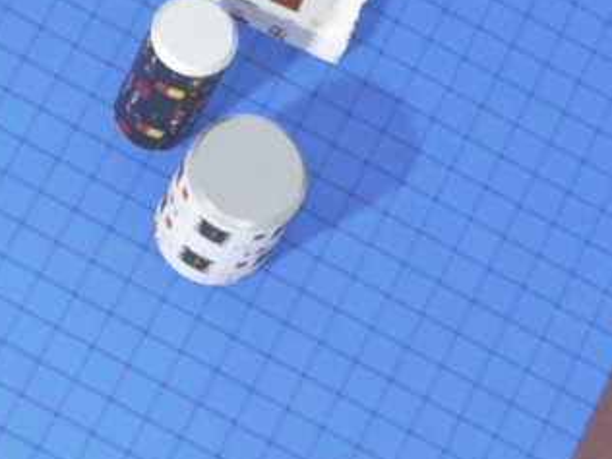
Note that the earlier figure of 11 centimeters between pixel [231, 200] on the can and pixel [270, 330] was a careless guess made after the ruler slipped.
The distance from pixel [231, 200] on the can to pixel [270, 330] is 13 centimeters.
